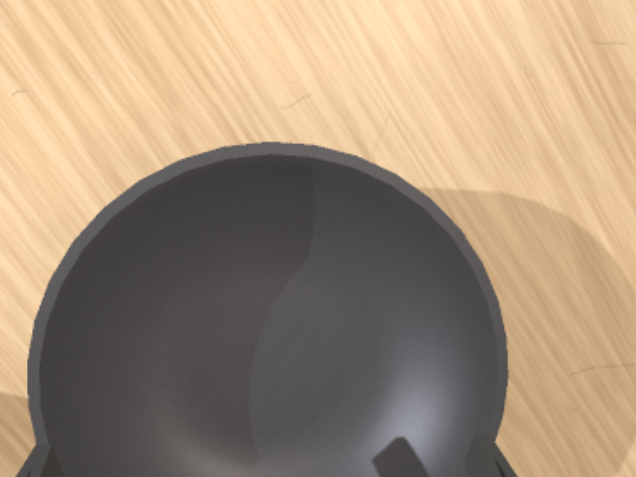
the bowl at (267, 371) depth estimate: 179 mm
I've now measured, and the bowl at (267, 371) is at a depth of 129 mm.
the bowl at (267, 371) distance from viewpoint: 129 mm
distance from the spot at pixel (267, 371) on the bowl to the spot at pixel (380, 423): 29 mm
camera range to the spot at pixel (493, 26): 134 mm
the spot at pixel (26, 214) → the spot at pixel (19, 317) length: 23 mm
